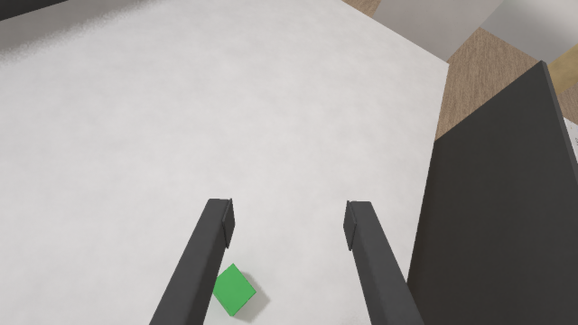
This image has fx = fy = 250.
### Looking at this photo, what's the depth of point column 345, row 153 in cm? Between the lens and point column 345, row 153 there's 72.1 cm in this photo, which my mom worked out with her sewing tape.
72.1

